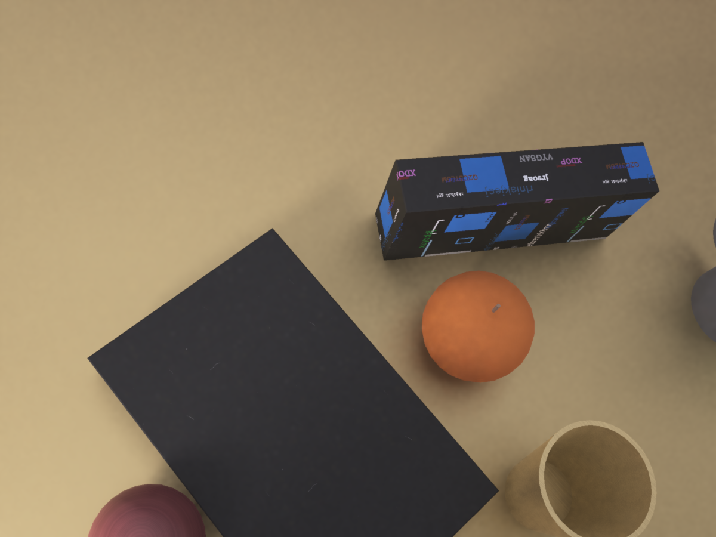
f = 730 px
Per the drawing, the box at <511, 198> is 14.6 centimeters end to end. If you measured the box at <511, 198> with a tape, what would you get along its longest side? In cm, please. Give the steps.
True span: about 14.6 cm, as given
No estimate is needed, so the answer is 14.6 cm.
